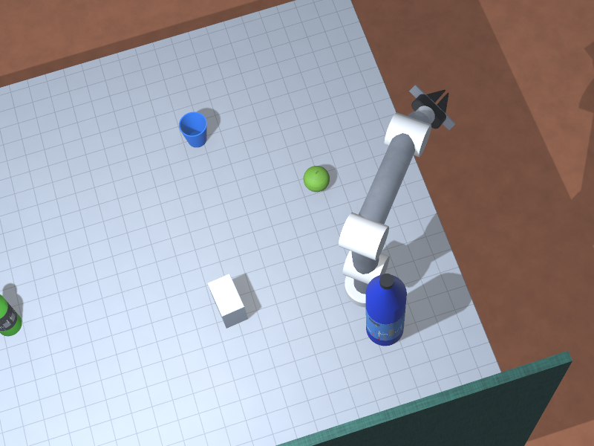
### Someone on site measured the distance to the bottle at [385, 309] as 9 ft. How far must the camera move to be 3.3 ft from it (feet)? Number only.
5.7

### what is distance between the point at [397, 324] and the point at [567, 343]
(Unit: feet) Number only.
3.9

